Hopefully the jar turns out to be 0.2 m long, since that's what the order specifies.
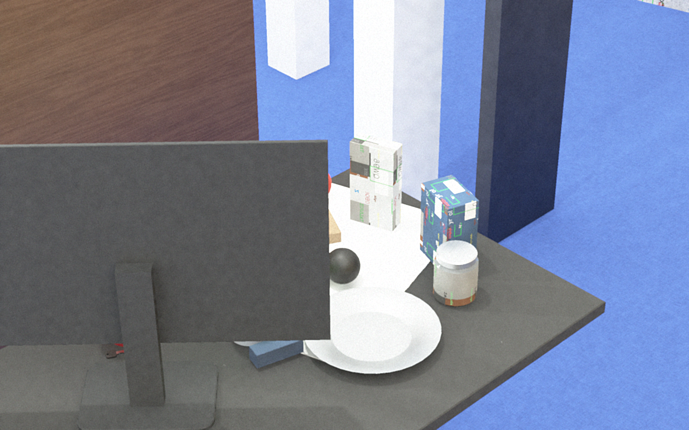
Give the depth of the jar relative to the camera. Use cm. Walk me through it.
Actual span ≈ 11.6 cm
Edge pixels: (454, 306), (457, 240)
Span in the image = √((457 − 454)² + (306 − 240)²) = 66 px
Focal length ≈ 1440 px
Depth = focal length × actual span / span in the image = 1440 × 11.6 / 66 = 253.1 cm
